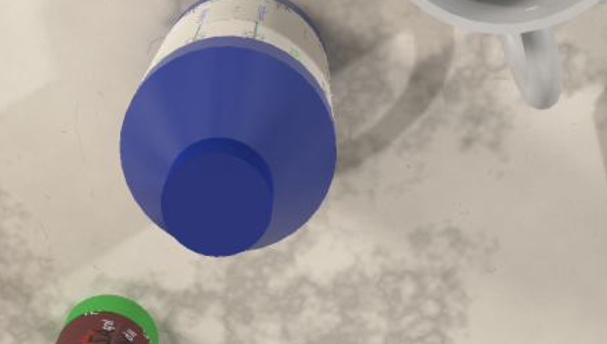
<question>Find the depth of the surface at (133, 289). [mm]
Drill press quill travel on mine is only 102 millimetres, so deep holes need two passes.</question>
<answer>approximately 432 millimetres</answer>
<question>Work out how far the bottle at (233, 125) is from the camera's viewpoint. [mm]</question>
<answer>approximately 281 millimetres</answer>
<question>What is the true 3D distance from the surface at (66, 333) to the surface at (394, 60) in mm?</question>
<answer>approximately 172 millimetres</answer>
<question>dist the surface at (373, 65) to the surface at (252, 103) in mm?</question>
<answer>approximately 121 millimetres</answer>
